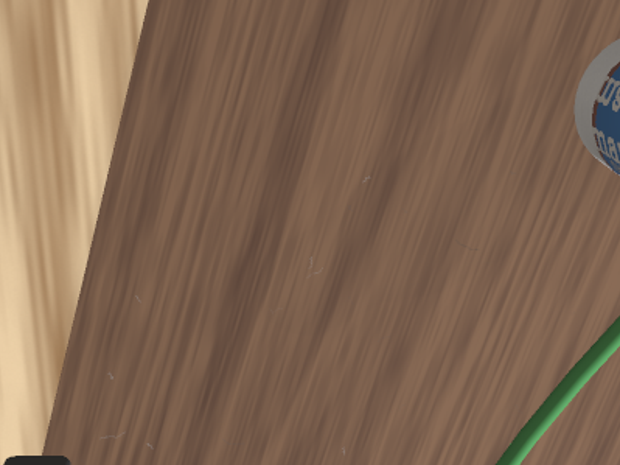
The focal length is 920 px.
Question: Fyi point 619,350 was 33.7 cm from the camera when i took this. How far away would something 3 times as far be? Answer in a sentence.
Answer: It works out to 101.1 cm.

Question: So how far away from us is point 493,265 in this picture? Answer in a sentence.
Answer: The depth is 32.3 cm.

